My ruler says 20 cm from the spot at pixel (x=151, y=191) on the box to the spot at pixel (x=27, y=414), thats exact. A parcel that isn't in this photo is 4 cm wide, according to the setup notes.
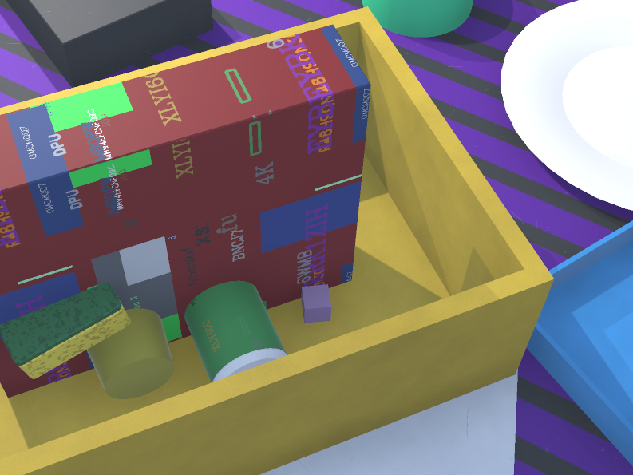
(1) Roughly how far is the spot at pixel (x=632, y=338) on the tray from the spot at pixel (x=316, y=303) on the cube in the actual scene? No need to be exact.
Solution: 22 cm.
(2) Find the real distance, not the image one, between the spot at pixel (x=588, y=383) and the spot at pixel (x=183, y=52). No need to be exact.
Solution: 45 cm.
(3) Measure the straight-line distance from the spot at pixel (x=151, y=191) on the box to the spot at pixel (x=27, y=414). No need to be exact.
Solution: 20 cm.
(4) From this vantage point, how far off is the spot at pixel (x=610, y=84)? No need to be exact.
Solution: 83 cm.
